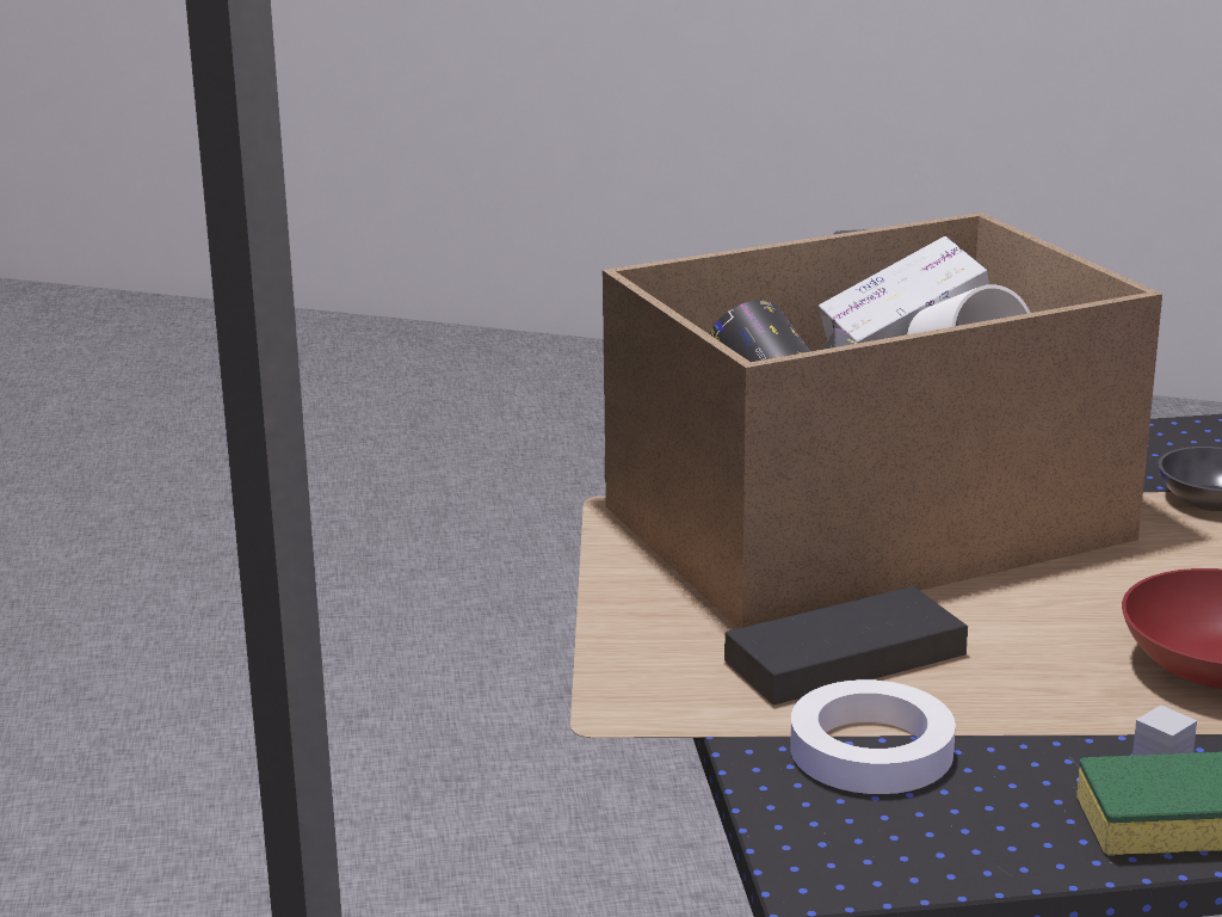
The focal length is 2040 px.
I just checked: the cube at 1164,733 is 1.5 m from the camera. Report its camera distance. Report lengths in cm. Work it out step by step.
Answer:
Distance = 150.0 cm (from the question)
Answer: 150.0 cm
